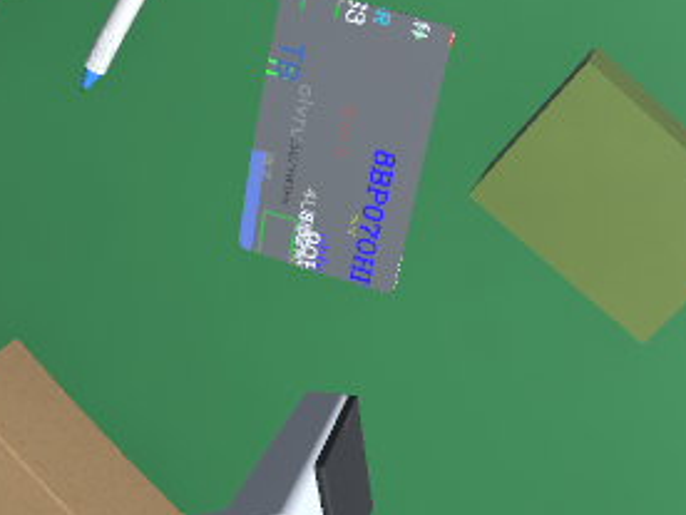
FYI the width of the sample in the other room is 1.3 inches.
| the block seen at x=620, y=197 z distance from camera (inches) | 9 |
